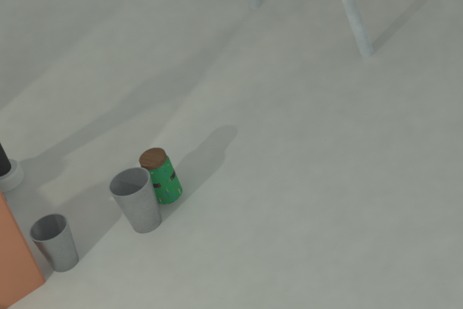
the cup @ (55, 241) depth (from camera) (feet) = 15
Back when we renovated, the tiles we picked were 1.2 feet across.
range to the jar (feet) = 16
